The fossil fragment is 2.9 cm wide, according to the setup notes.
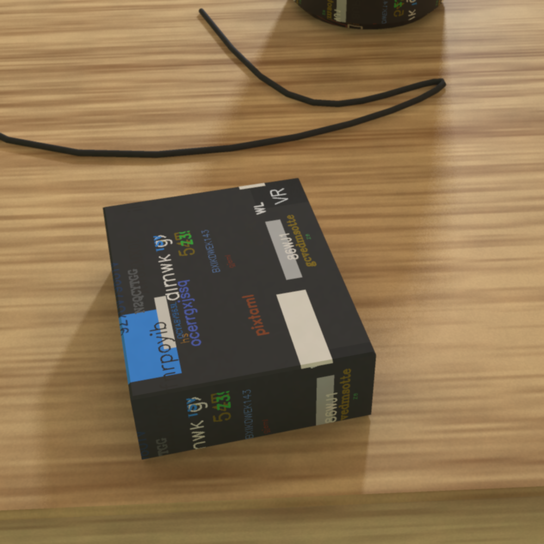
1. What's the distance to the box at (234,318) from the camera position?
27.5 cm
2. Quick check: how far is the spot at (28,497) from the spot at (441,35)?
33.2 cm
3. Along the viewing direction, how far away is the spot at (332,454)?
27.1 cm
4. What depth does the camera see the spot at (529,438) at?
27.5 cm
